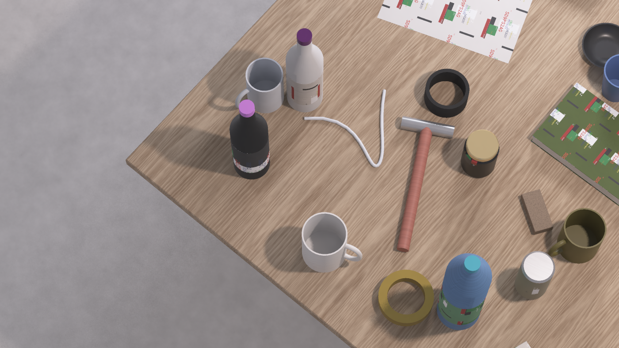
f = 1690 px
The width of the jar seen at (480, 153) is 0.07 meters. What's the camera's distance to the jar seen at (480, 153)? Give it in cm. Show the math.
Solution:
Actual span ≈ 7.0 cm (from the question)
Edge pixels: (463, 149), (496, 158)
Span in pixels = √((496 − 463)² + (158 − 149)²) = 34 px
Distance = focal length × actual span / span in pixels = 1690 × 7.0 / 34 = 347.9 cm
